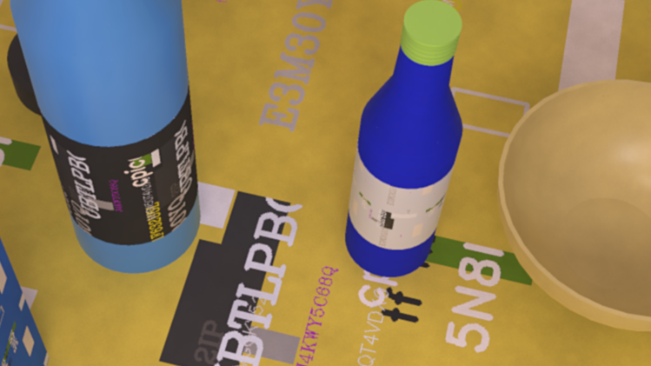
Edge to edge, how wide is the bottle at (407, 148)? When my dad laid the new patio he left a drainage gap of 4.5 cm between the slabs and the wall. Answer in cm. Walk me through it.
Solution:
Distance from the camera ≈ 64.4 cm
Edge pixels: (359, 124), (457, 151)
Size in pixels = √((457 - 359)² + (151 - 124)²) = 102 px
Focal length ≈ 1110 px
Real size = distance from the camera · size in pixels / focal length = 64.4 · 102 / 1110 = 5.9 cm
